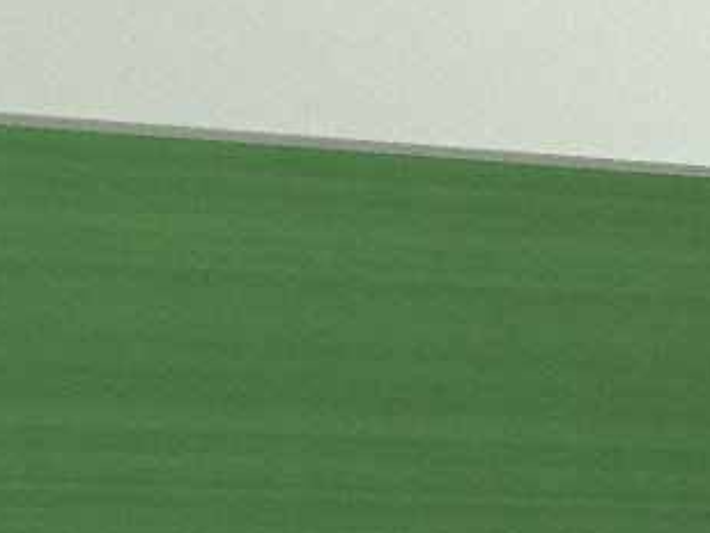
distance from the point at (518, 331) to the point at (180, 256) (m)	0.04
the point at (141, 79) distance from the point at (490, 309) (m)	0.04
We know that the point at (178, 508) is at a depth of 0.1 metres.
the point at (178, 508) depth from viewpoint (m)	0.1
